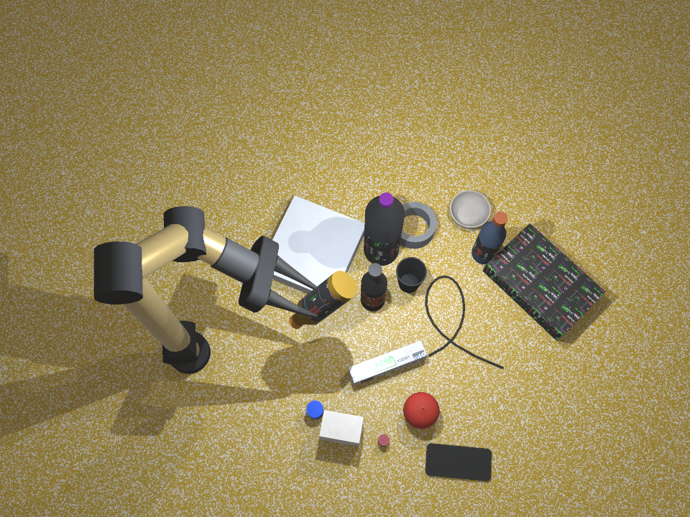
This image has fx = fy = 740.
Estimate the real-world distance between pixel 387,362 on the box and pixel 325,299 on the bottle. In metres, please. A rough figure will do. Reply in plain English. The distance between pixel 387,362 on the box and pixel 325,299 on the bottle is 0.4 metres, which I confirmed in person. Measured point to point, pixel 387,362 on the box and pixel 325,299 on the bottle are 0.4 metres apart.
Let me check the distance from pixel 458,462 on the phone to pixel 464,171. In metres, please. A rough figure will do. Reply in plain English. From pixel 458,462 on the phone to pixel 464,171 it is 0.8 metres.
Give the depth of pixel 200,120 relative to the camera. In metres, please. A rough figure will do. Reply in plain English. Pixel 200,120 has a depth from the camera of 2.2 metres.
